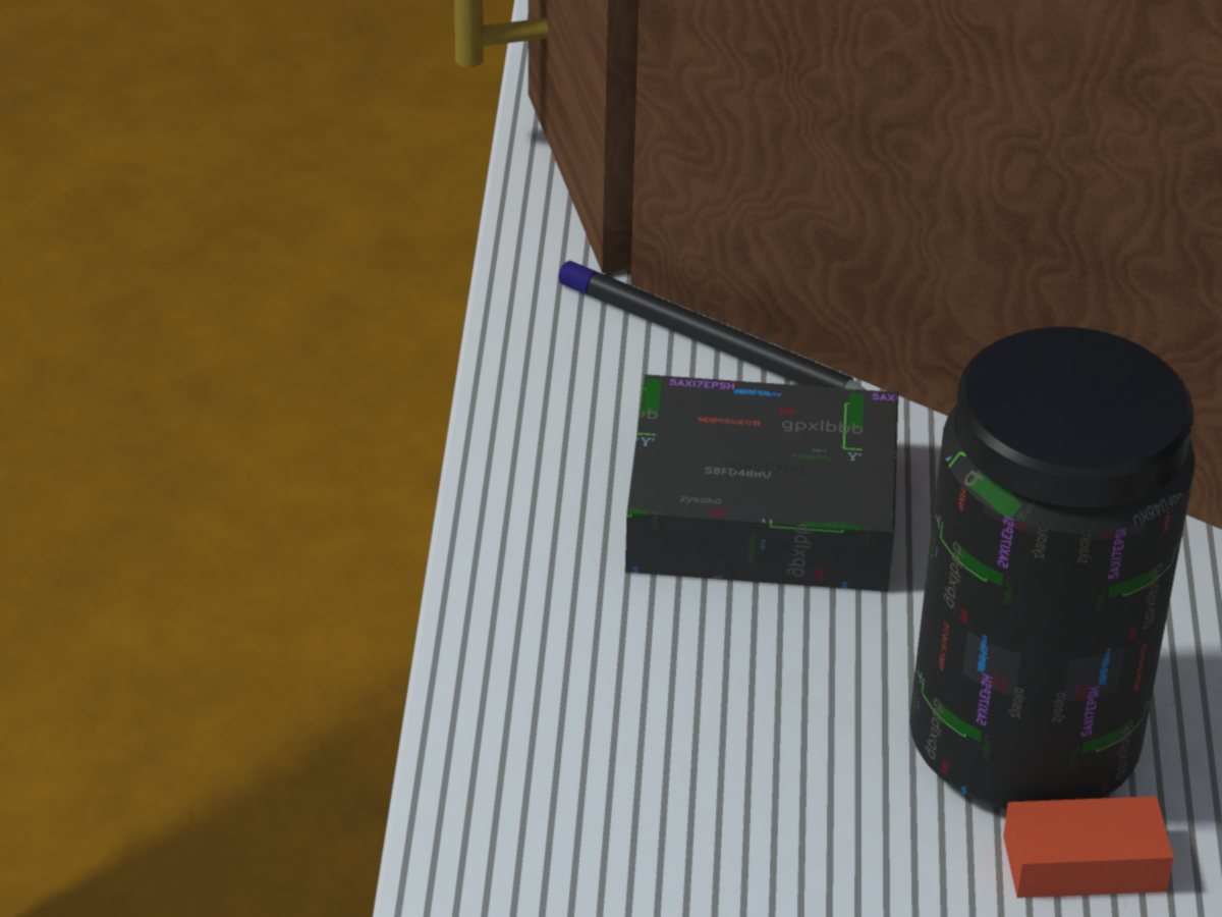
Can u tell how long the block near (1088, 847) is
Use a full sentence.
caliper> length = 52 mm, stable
The true length of the block near (1088, 847), not its pixel size, is 52 mm.
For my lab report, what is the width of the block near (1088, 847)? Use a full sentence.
The physical width of the block near (1088, 847) comes out to 31 mm.
